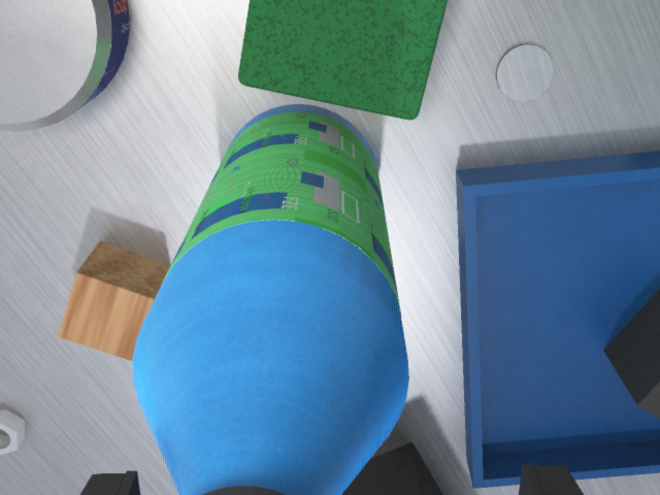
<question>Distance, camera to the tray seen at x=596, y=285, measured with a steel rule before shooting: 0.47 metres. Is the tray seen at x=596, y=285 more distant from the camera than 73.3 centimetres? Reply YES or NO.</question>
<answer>NO</answer>
